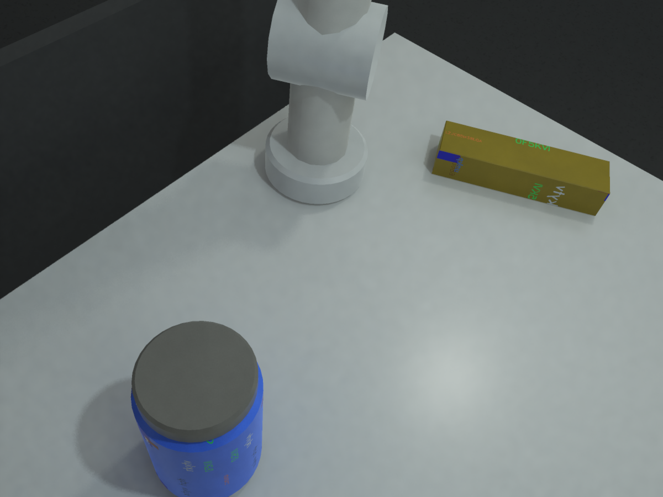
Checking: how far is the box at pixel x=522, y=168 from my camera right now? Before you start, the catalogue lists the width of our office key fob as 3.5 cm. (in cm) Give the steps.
Actual size ≈ 5.6 cm
Edges: (517, 195), (531, 142)
Size in the image = √((531 - 517)² + (195 - 142)²) = 55 px
Focal length ≈ 630 px
Distance from the camera = focal length × actual size / size in the image = 630 × 5.6 / 55 = 64.1 cm
